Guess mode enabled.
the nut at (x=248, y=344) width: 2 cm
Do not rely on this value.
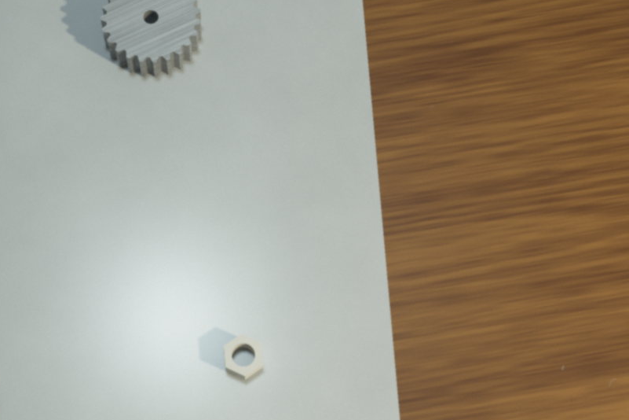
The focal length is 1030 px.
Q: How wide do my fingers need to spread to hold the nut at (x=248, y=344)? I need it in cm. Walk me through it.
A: Depth ≈ 43.9 cm
Edge pixels: (225, 358), (262, 355)
Size in the image = √((262 - 225)² + (358 - 355)²) = 37 px
True size = depth · size in the image / focal length = 43.9 · 37 / 1030 = 1.6 cm
